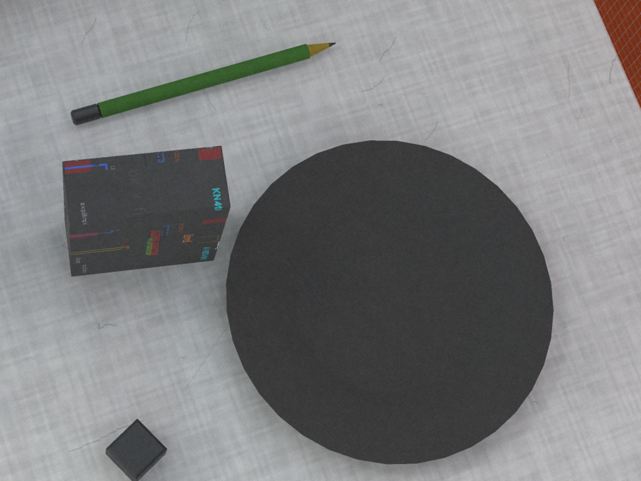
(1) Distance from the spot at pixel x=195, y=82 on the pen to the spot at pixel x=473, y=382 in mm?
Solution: 213 millimetres
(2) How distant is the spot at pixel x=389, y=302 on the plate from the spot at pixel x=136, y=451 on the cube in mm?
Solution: 153 millimetres
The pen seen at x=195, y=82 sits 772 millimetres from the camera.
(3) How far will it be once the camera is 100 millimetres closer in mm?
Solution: 672 millimetres
